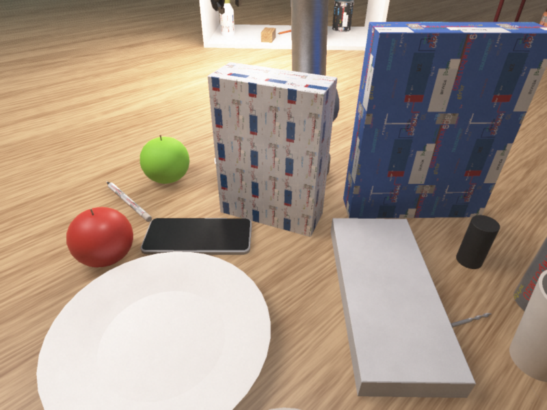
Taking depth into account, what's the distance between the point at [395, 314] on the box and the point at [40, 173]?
65.4 cm

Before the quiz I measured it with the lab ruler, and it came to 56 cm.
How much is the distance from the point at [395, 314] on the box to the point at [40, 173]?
56 cm

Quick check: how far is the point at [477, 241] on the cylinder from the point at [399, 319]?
14.2 cm

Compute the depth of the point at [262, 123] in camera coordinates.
42.2 cm

